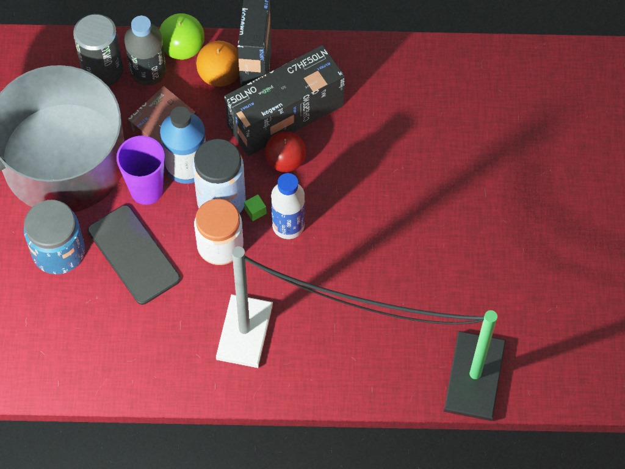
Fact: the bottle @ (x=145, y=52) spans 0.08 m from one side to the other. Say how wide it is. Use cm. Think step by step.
True size: about 8.0 cm (given)
There's nothing to calculate: the width is 8.0 cm.
